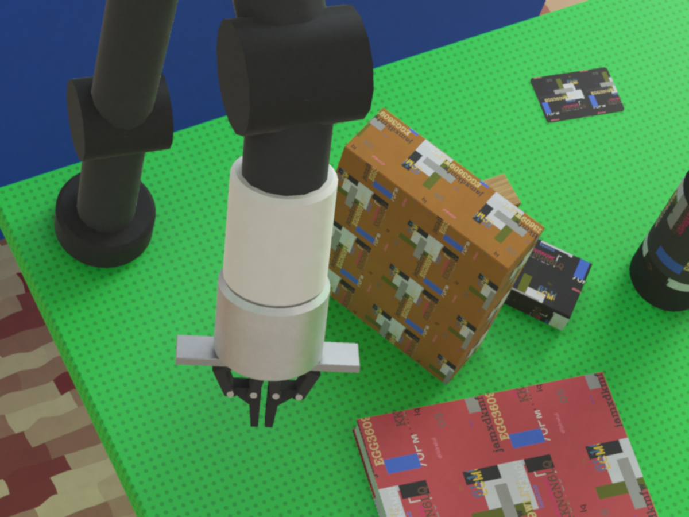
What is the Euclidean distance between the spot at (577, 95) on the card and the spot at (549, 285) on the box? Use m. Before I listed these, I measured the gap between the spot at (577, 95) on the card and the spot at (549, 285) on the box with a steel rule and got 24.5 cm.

0.245

